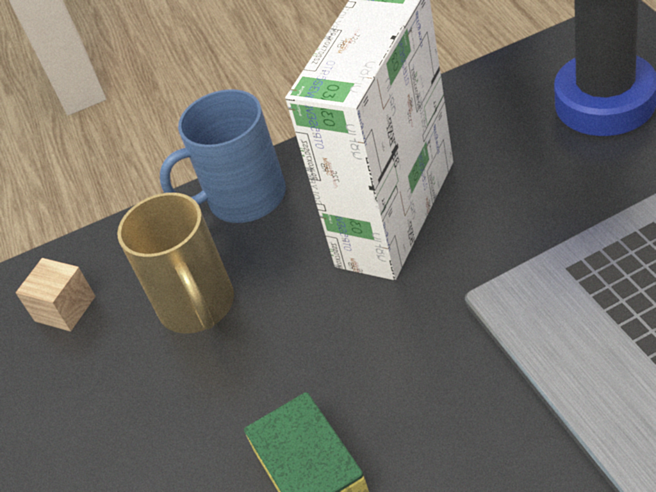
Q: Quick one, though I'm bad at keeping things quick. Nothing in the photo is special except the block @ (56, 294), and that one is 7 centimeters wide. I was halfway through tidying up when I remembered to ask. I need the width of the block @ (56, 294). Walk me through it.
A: Physical size = 7.0 cm (given)
No estimate is needed, so the answer is 7.0 cm.
